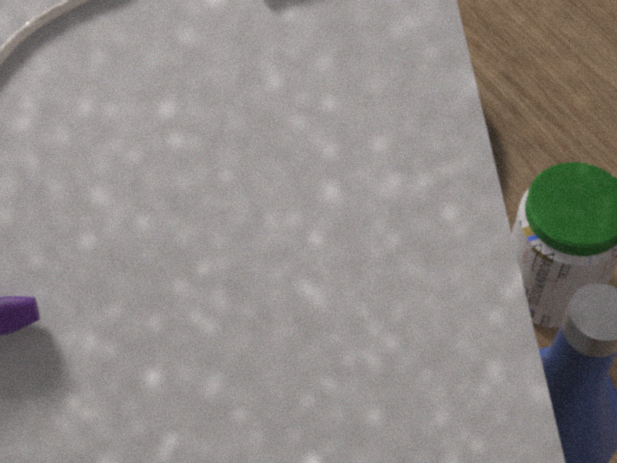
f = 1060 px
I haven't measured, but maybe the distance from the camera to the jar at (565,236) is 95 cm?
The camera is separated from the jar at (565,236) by 72.5 cm.
